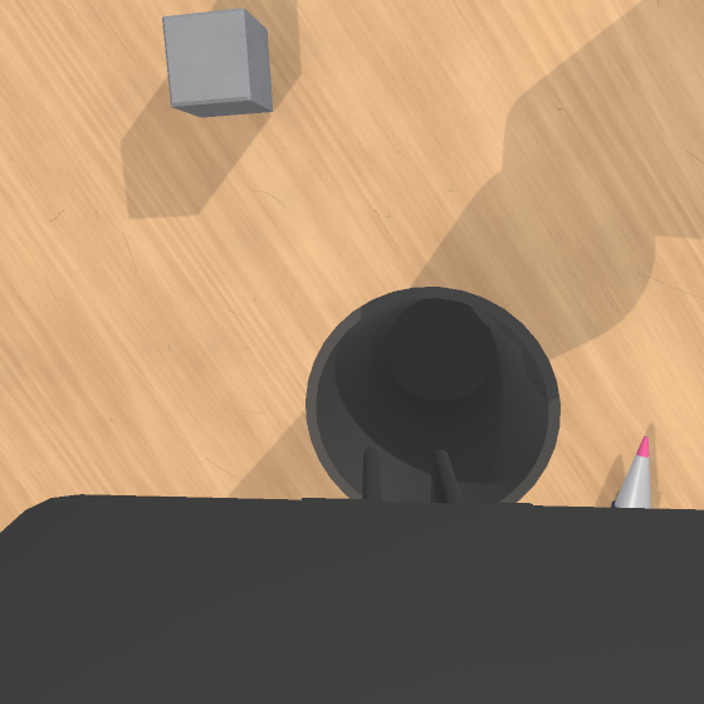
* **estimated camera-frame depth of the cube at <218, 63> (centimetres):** 22.4
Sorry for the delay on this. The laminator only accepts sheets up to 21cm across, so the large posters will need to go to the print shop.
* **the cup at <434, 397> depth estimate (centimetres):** 26.2
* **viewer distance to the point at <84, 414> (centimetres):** 29.4
